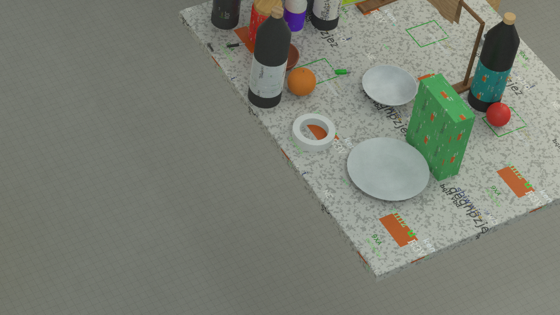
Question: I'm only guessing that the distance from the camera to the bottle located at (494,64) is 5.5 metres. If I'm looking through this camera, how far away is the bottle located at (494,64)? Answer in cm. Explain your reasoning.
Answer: True size ≈ 8.5 cm
Opposite edges: (479, 57), (511, 67)
Size in pixels = √((511 - 479)² + (67 - 57)²) = 34 px
Focal length ≈ 1500 px
Depth = focal length × true size / size in pixels = 1500 × 8.5 / 34 = 375.0 cm
